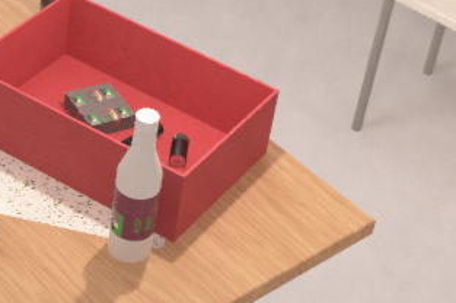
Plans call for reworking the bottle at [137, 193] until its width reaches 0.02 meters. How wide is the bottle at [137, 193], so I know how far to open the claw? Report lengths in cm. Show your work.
Distance from the camera ≈ 184.4 cm
Edges: (115, 181), (160, 188)
Size in the image = √((160 - 115)² + (188 - 181)²) = 46 px
Focal length ≈ 1410 px
Physical size = distance from the camera · size in the image / focal length = 184.4 · 46 / 1410 = 6.0 cm
